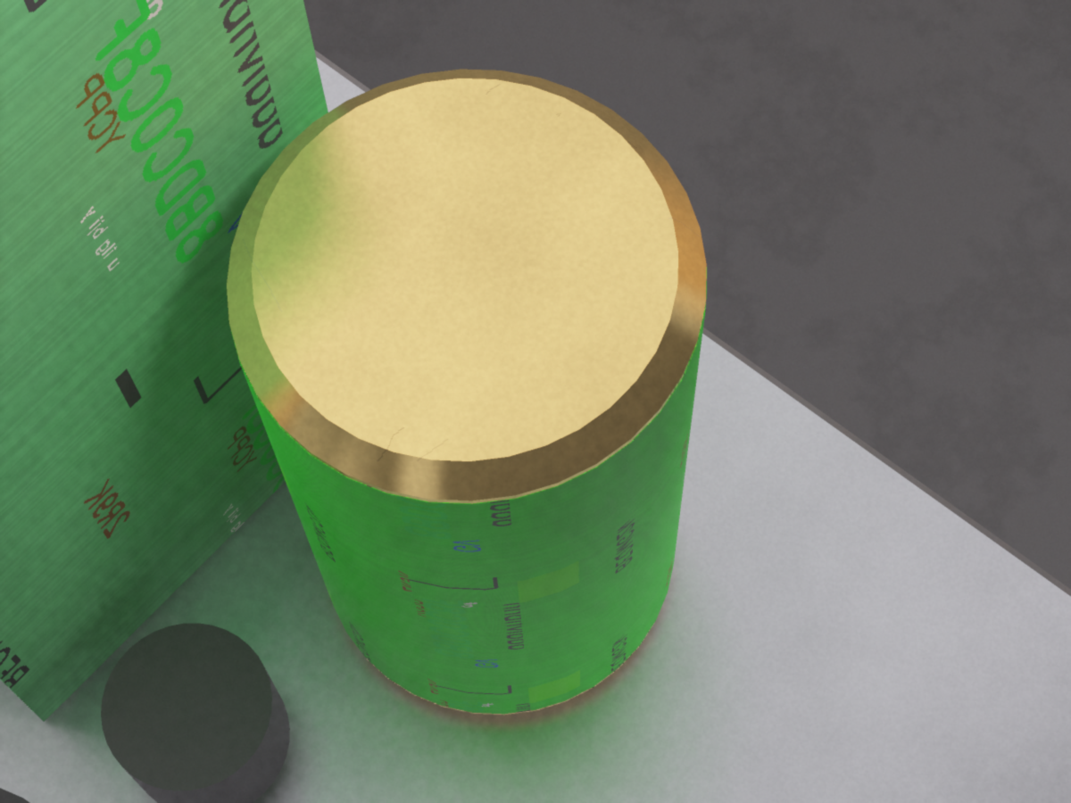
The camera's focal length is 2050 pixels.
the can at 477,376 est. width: 6.6 cm
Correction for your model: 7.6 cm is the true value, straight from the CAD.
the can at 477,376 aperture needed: 7.6 cm
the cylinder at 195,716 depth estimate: 41 cm
